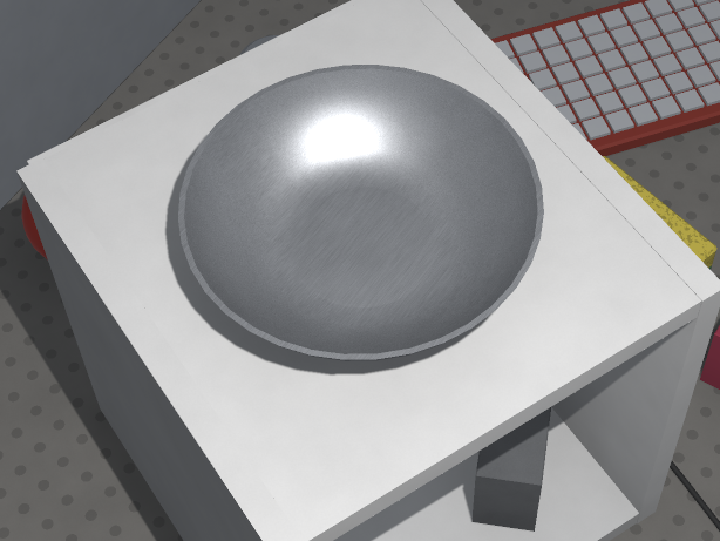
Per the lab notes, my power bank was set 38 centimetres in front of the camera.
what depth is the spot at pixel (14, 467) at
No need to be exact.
100 centimetres.
